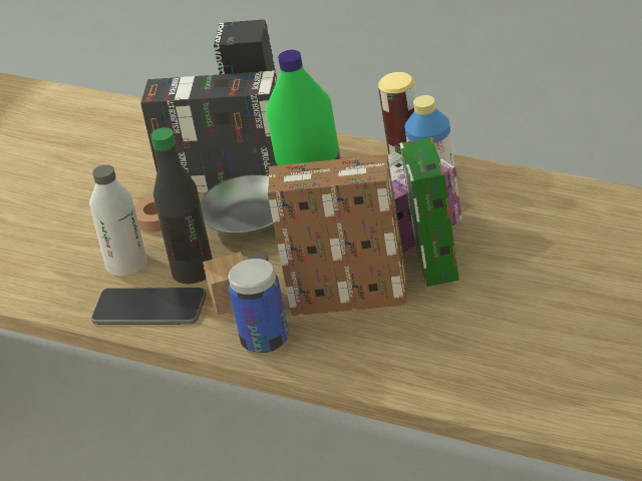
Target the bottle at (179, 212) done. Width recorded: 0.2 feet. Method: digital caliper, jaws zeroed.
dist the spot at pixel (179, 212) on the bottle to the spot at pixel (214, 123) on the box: 0.7 feet.
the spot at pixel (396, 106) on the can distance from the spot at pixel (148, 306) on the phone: 1.6 feet.
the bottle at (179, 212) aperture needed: 0.2 feet.
